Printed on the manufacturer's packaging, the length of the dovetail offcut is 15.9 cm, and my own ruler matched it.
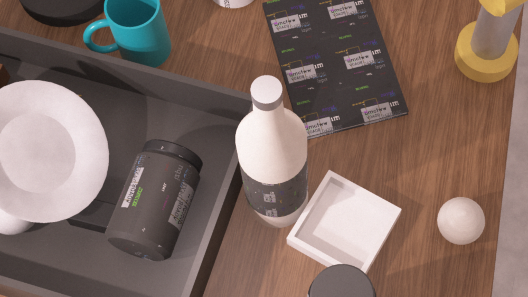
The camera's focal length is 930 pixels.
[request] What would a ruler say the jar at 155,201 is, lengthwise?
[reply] Around 14 cm
